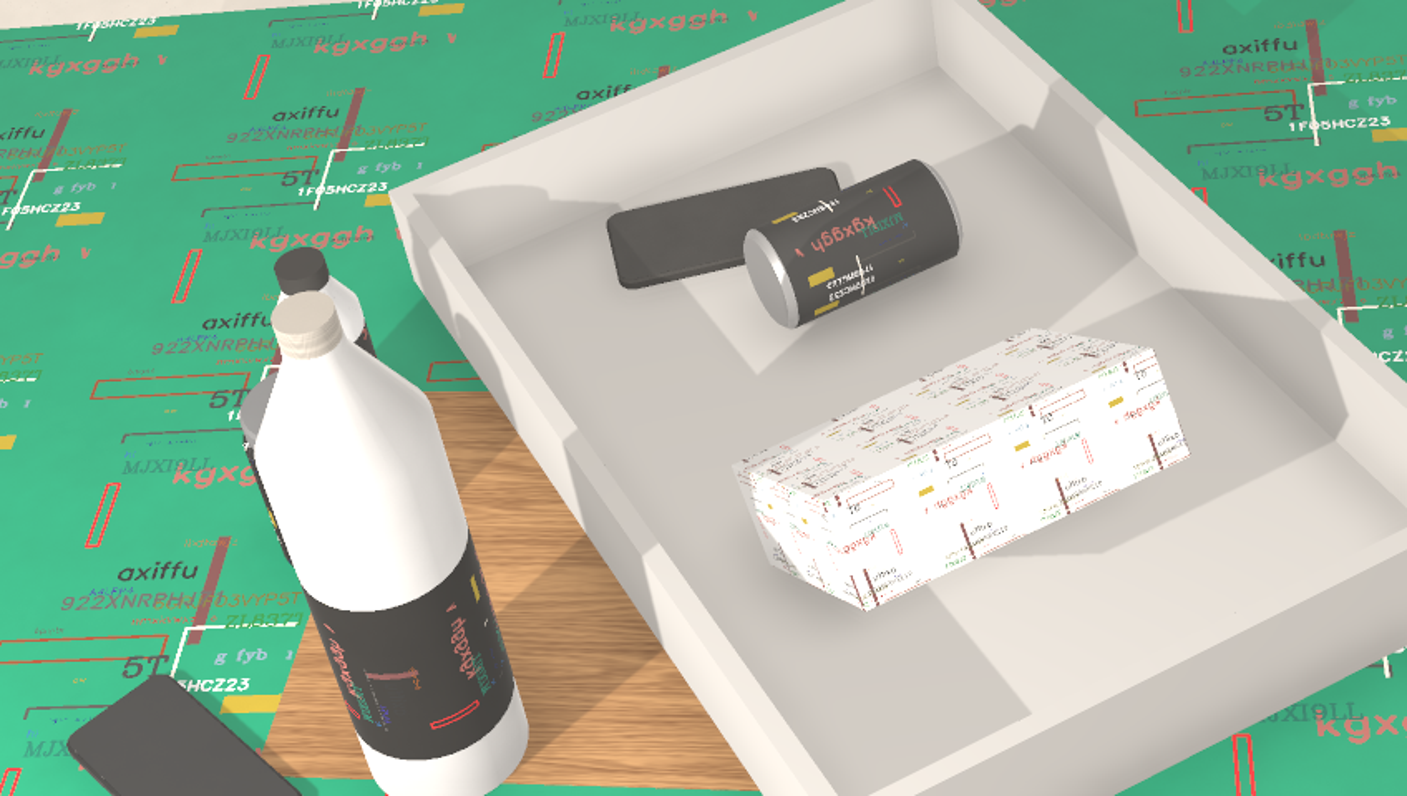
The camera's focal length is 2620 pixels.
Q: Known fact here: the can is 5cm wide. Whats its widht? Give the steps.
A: True size = 5.0 cm (as stated)
There's nothing to calculate: the width is 5.0 cm.
